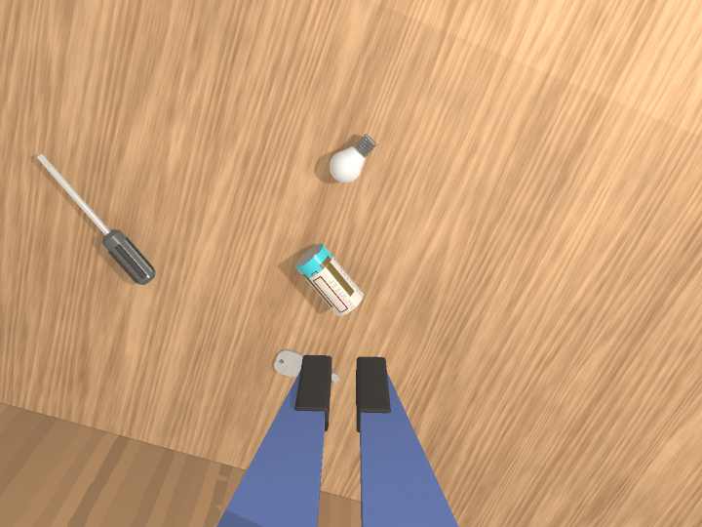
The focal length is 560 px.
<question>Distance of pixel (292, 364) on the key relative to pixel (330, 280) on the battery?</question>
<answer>3.6 in</answer>
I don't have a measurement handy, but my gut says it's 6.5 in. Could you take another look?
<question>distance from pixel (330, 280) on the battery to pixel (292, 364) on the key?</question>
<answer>3.6 in</answer>
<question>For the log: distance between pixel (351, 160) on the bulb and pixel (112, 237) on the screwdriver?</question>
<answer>7 in</answer>
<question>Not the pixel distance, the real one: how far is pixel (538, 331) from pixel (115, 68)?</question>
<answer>14.4 in</answer>
